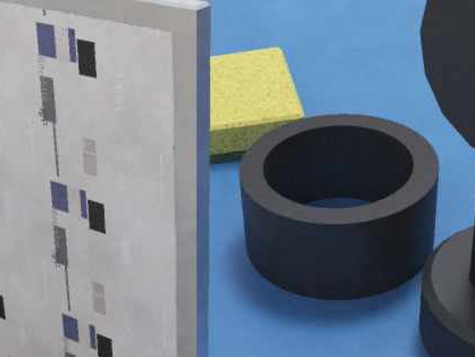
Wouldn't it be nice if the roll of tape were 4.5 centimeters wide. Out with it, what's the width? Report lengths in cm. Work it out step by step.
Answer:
Depth ~ 45.1 cm
Opposite edges: (242, 206), (435, 206)
Apparent size = 435 - 242 = 193 px
Focal length ~ 900 px
True size = depth * apparent size / focal length = 45.1 * 193 / 900 = 9.7 cm
